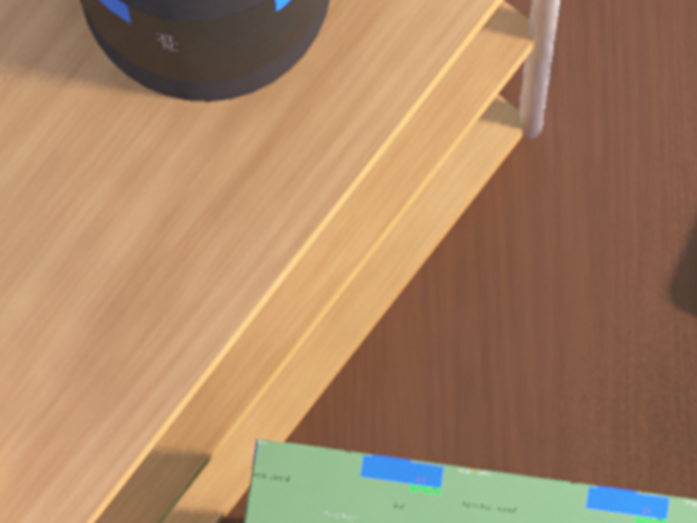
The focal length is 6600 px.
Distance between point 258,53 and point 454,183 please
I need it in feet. 1.6 ft
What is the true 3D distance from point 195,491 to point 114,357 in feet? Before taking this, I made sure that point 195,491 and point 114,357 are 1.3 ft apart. 1.3 ft
